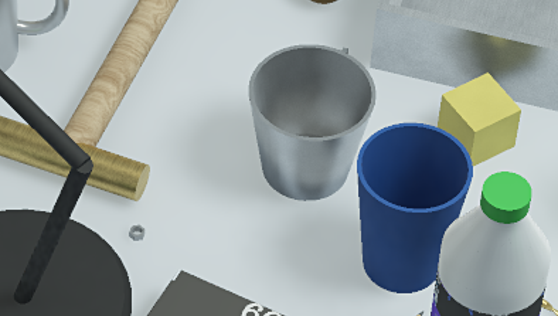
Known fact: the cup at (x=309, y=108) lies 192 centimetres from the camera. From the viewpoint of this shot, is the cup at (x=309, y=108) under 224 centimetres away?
yes

